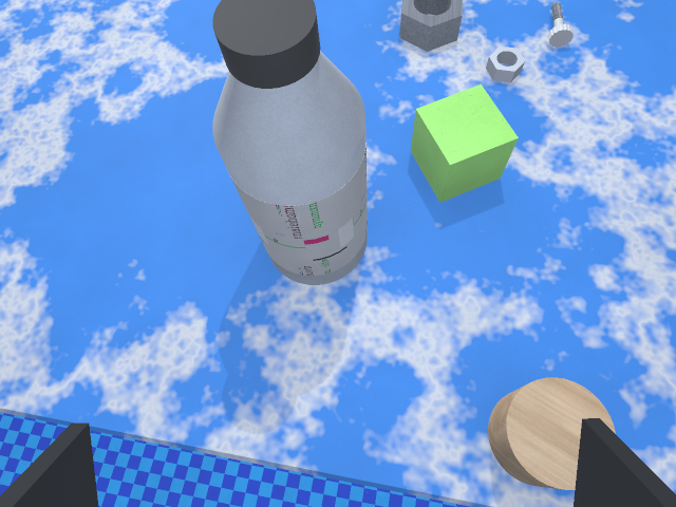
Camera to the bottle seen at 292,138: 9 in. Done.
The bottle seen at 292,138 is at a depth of 9 in.
